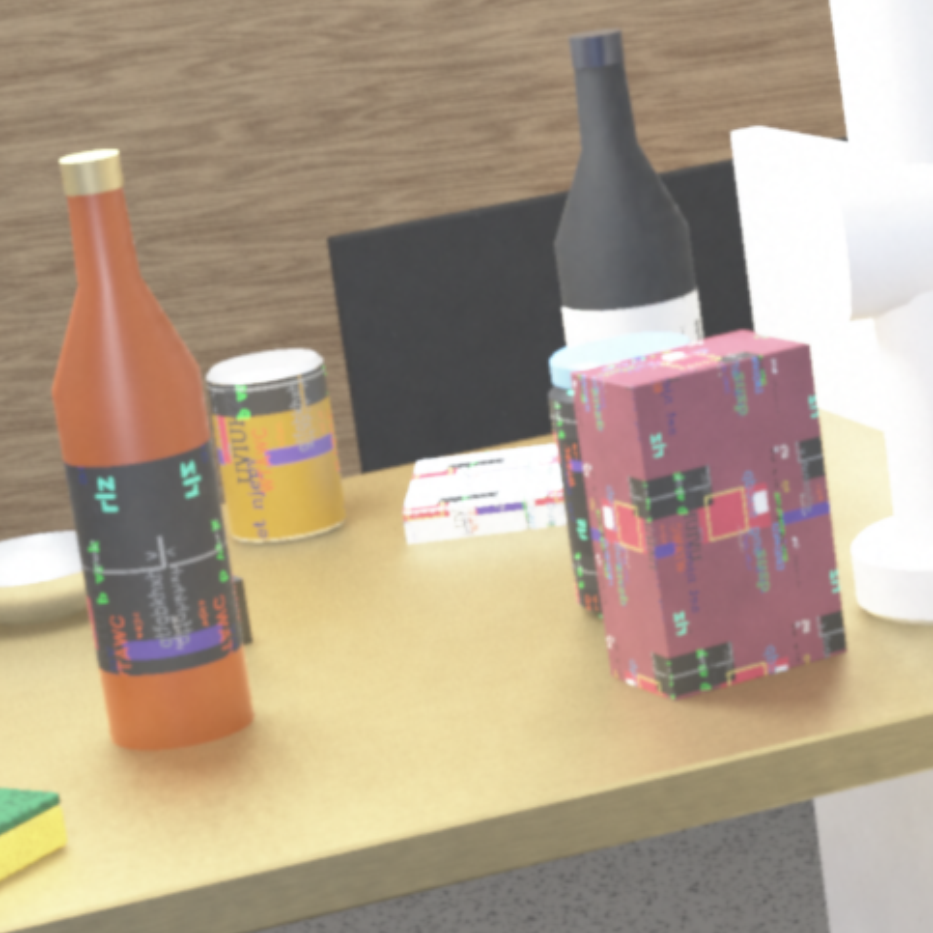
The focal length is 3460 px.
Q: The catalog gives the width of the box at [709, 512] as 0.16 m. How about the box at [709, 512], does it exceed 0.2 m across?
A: no
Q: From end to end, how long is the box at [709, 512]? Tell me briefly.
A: 0.23 m end to end.
